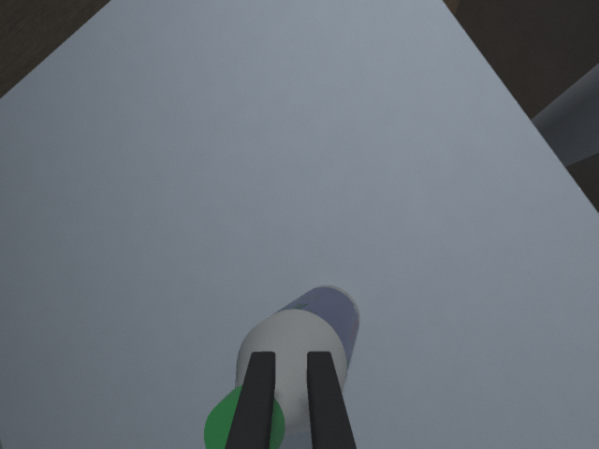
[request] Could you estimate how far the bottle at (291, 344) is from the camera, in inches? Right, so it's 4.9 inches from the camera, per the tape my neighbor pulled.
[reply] 4.9
